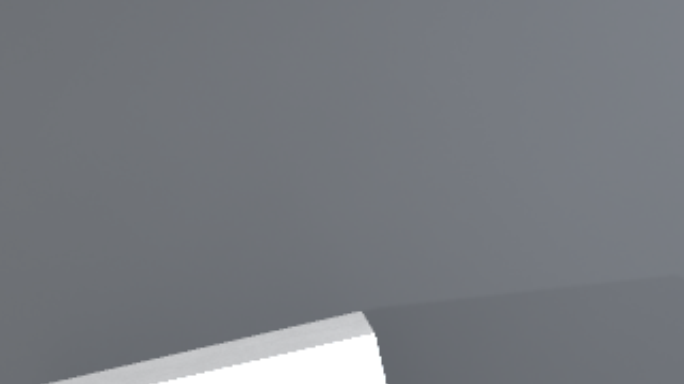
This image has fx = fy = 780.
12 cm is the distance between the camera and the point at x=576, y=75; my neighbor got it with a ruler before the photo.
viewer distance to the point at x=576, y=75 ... 12 cm
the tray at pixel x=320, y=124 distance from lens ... 11.8 cm
